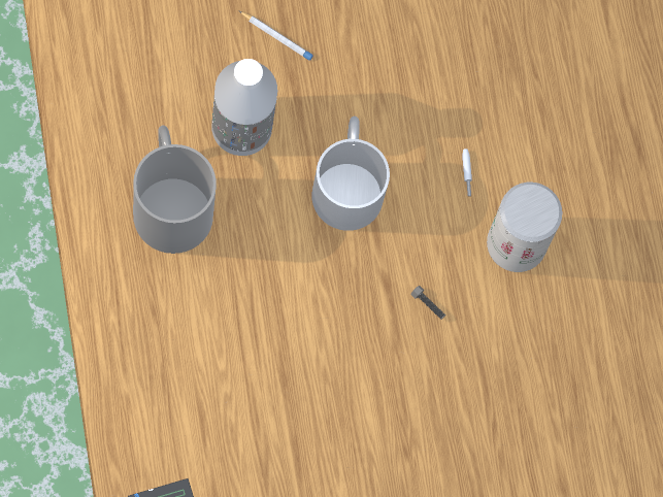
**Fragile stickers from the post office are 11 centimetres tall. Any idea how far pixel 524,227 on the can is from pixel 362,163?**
About 22 centimetres

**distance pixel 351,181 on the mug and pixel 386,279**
About 12 centimetres

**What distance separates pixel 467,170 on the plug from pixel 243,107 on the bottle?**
About 28 centimetres

